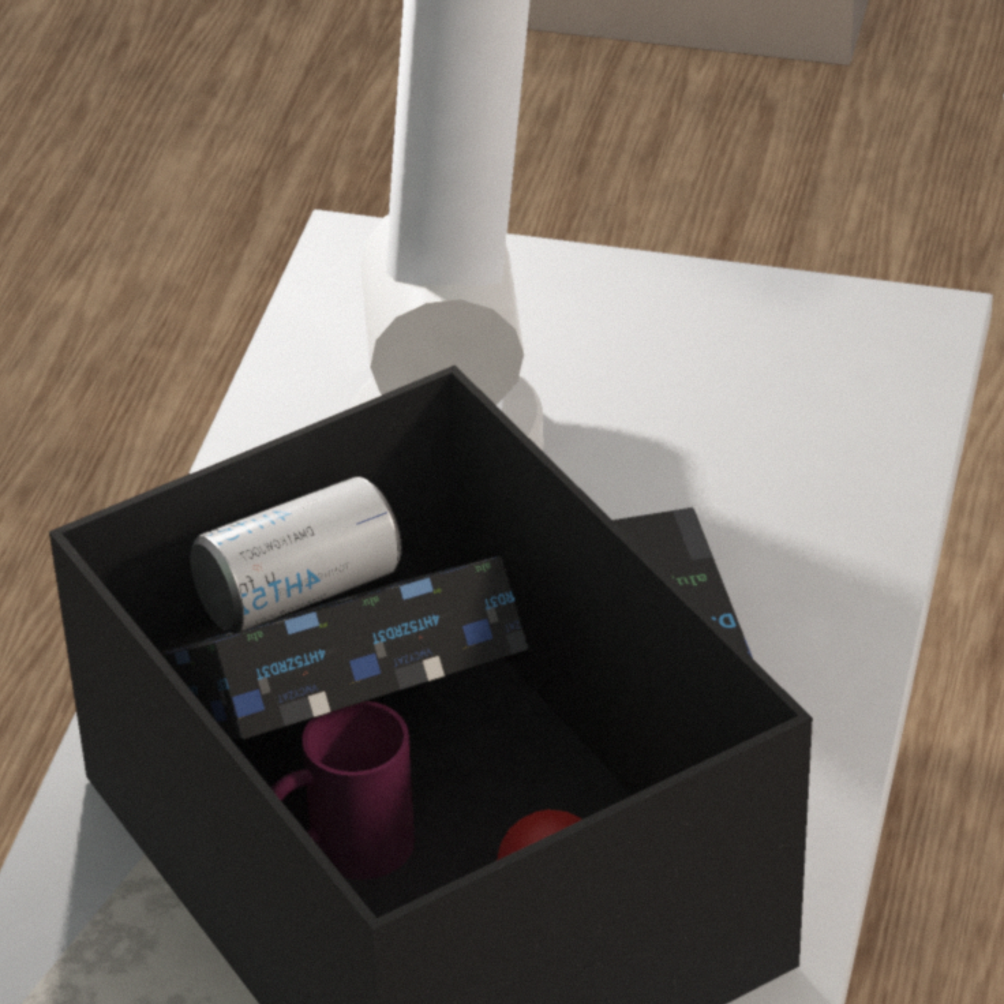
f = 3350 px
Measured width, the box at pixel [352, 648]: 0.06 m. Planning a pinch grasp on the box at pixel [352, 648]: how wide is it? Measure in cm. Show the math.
Real size ≈ 6.0 cm (your figure)
So the width is 6.0 cm.
